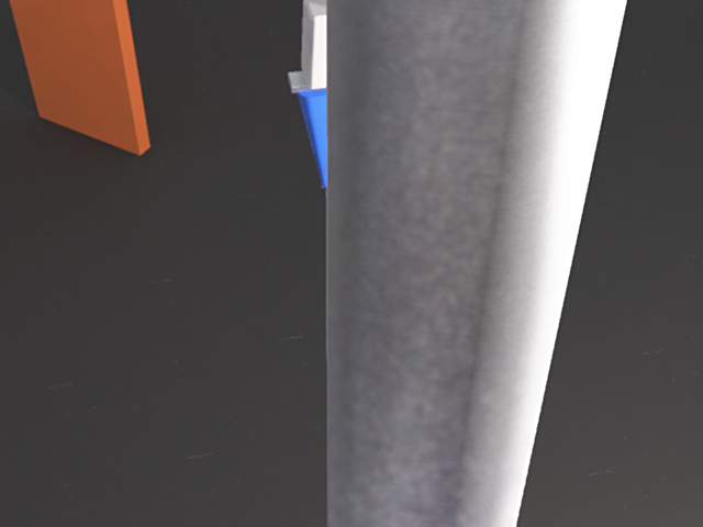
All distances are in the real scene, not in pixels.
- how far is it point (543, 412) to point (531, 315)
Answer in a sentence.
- Taking depth into account, point (543, 412) and point (531, 315) are 1.473 m apart.
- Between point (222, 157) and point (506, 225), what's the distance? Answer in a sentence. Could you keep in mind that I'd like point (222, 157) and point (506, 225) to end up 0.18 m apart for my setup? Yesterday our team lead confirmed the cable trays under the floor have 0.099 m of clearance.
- The direct distance between point (222, 157) and point (506, 225) works out to 1.983 m.
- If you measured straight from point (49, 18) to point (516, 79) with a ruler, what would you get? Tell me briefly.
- Straight-line distance, point (49, 18) to point (516, 79): 1.994 m.
